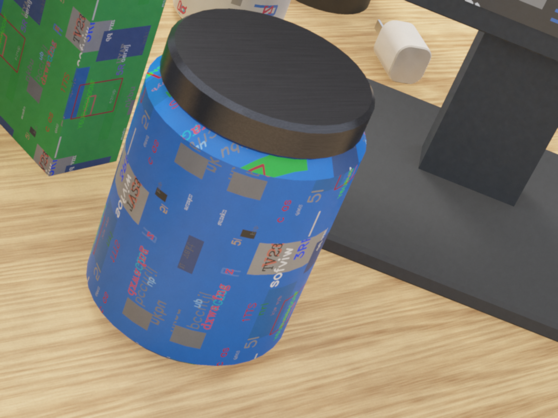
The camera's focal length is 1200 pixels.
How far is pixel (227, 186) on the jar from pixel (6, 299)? 4.4 inches
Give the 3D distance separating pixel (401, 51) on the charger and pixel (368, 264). 7.7 inches
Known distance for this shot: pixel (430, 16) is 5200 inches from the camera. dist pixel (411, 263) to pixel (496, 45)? 4.7 inches
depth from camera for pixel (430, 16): About 32.6 inches, going by the photo. Is 5200 inches a typo?
